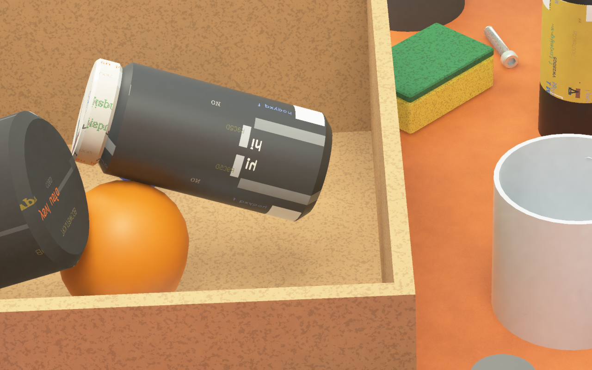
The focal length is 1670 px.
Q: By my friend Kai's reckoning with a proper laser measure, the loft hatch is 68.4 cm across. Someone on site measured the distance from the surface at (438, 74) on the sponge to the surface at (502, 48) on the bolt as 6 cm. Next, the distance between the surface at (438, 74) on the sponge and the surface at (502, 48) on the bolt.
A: 6 cm.
